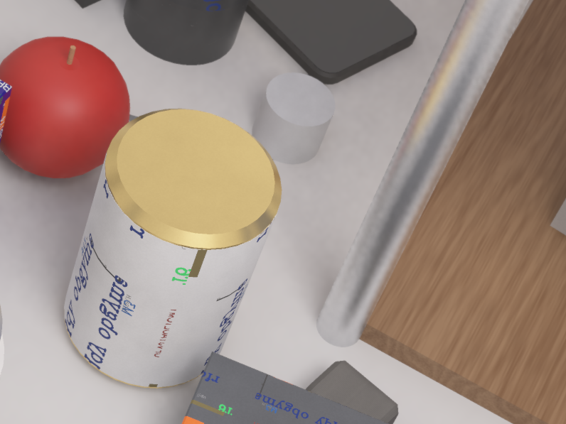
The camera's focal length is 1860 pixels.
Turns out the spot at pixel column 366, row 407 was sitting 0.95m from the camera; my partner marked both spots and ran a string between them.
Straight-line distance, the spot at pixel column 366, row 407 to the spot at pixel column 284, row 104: 0.2m.
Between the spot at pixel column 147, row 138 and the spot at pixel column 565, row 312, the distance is 0.28m.
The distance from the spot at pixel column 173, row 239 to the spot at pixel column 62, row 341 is 0.13m.
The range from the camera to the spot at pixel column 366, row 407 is 0.95m.
